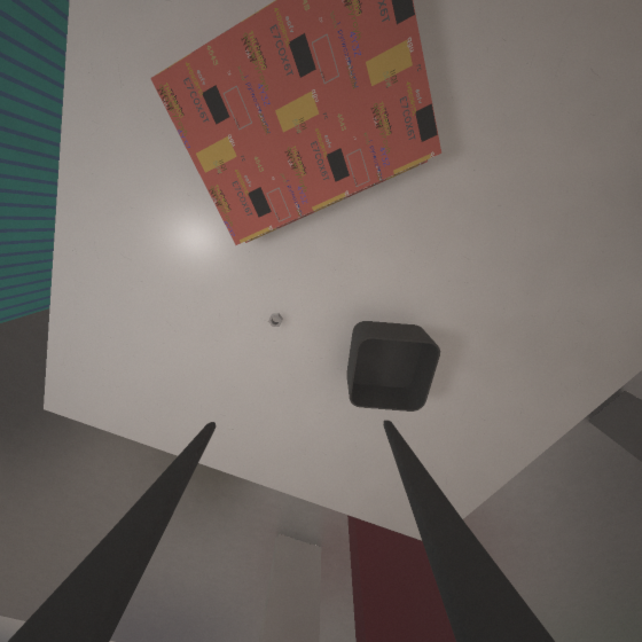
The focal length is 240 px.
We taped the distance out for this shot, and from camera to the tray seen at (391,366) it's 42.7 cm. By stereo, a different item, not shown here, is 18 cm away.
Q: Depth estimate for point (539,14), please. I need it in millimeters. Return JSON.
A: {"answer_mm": 261}
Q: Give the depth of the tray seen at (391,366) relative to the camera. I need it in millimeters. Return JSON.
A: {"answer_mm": 427}
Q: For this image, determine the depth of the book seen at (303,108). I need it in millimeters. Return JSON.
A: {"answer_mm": 263}
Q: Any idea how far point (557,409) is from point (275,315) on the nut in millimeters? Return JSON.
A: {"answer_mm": 554}
